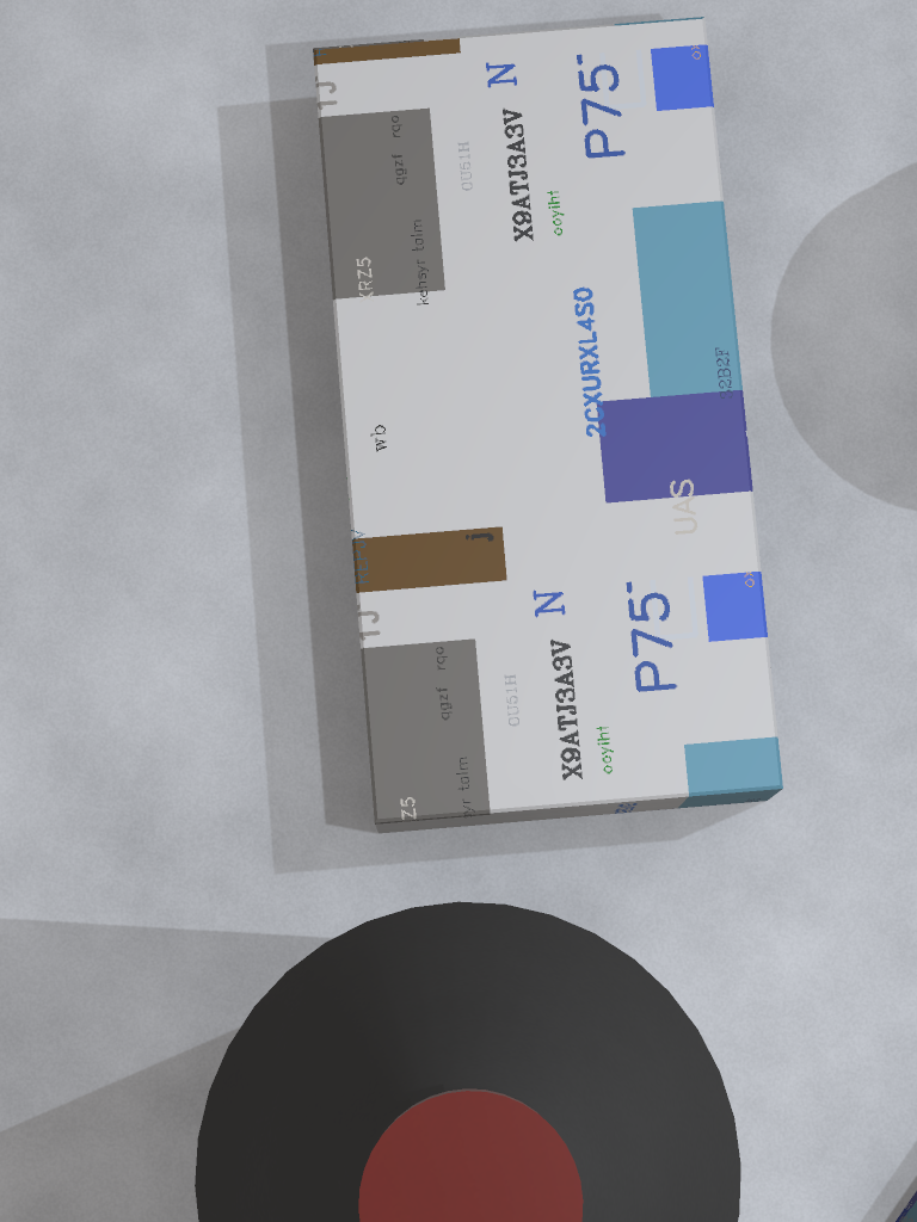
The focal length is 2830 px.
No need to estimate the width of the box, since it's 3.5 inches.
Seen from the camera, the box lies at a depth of 24.6 inches.
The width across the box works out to 3.5 inches.
